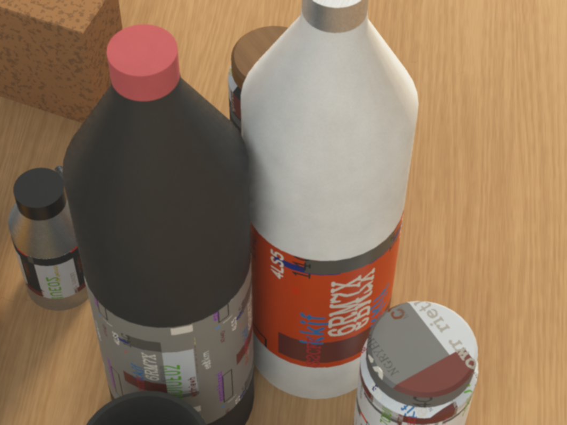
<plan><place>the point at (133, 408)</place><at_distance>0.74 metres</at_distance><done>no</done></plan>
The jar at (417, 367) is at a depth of 0.653 metres.
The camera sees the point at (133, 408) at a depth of 0.67 metres.
